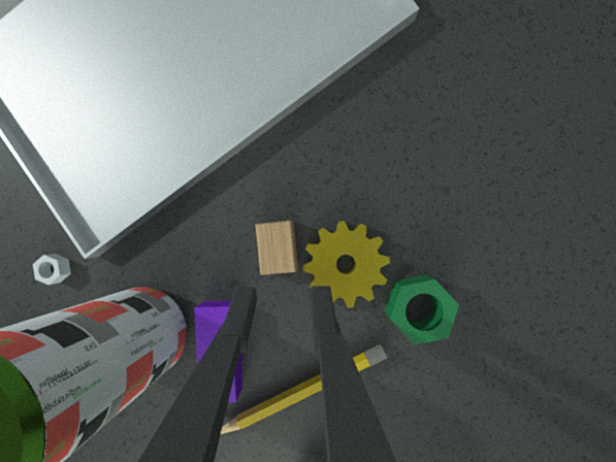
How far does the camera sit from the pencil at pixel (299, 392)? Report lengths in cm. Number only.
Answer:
21.6
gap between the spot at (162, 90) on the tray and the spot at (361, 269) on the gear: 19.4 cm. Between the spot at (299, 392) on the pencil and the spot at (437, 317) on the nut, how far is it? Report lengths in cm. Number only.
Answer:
10.8
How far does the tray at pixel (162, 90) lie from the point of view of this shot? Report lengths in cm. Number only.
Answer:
22.8
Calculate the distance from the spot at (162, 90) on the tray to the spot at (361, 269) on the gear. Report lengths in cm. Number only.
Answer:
19.4
